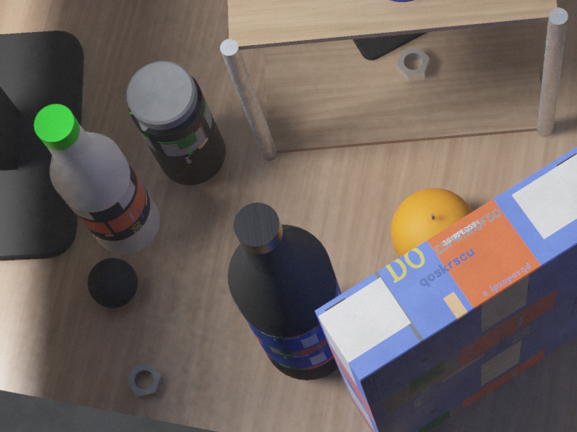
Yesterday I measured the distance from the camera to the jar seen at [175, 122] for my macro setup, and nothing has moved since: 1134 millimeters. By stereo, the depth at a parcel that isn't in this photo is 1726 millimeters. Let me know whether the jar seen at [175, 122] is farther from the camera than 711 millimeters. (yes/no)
yes
